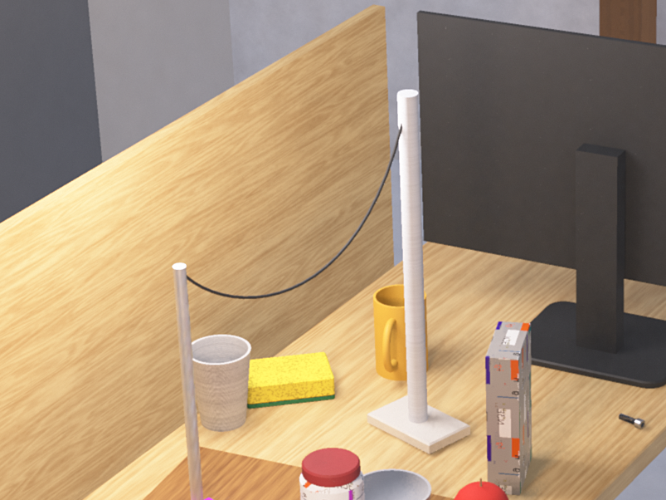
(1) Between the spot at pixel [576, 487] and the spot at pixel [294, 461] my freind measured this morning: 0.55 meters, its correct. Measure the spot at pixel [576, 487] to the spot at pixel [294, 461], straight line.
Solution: 0.55 meters
